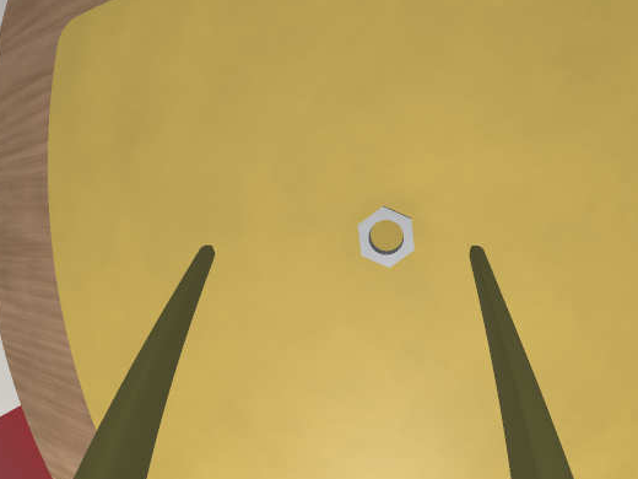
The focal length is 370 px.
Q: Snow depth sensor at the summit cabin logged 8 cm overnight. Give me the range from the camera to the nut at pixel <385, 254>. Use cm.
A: 13.1 cm.
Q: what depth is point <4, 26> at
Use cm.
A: 18.4 cm.
